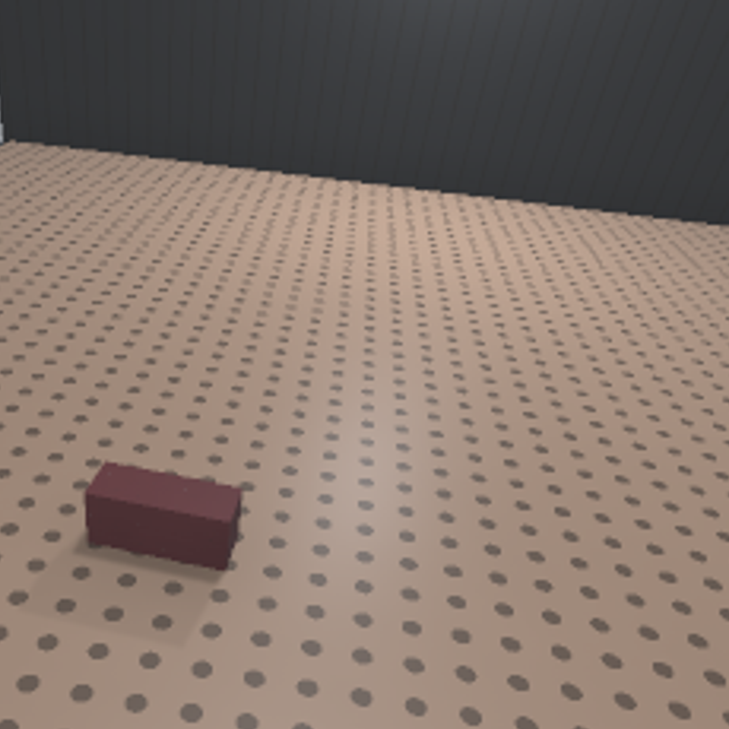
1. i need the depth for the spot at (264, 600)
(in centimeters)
29.6
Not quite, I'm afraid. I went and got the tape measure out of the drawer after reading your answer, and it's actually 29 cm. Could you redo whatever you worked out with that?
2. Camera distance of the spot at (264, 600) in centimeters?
29
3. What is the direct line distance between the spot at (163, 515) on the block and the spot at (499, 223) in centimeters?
66.9
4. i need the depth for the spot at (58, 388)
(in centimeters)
41.7
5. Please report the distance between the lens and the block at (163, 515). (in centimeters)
29.1
